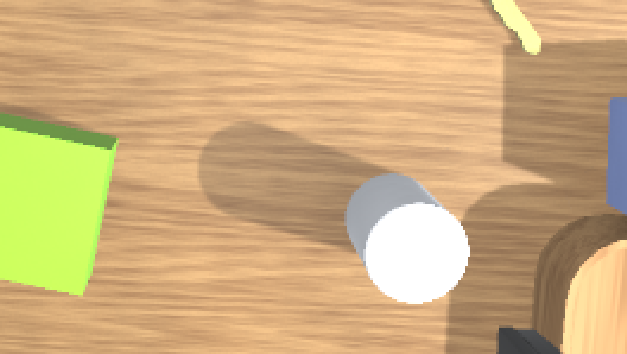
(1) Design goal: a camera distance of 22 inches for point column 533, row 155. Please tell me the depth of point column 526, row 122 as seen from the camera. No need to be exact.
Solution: Point column 526, row 122 has a depth from the camera of 12 inches.
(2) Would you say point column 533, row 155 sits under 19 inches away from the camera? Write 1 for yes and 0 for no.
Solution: 1
